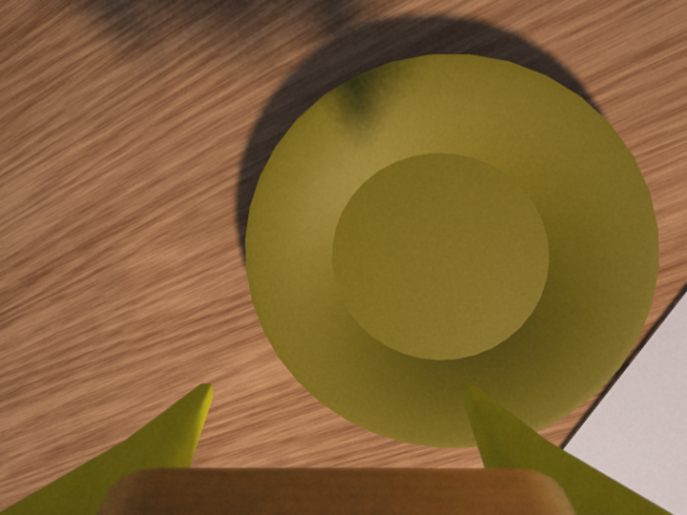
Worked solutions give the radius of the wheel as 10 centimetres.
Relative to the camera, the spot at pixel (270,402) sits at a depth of 23 centimetres.
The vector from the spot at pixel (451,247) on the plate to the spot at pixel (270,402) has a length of 10.9 centimetres.
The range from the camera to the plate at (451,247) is 19.2 centimetres.
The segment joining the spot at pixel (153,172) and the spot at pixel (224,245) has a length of 4.4 centimetres.
